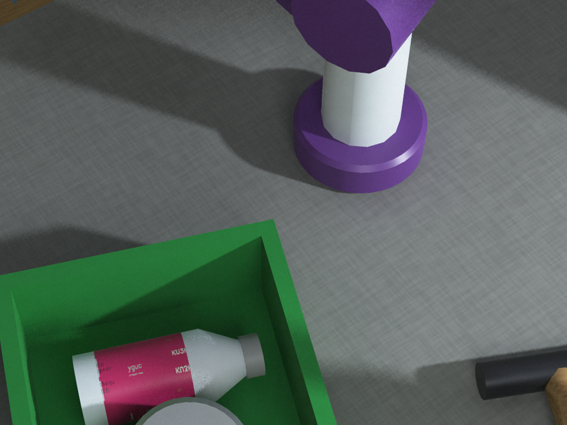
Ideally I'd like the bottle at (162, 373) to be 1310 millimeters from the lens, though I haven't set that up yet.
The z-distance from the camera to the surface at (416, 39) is 1101 millimeters.
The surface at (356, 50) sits 879 millimeters from the camera.
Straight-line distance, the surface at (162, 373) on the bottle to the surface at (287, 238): 176 millimeters.
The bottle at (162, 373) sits 854 millimeters from the camera.
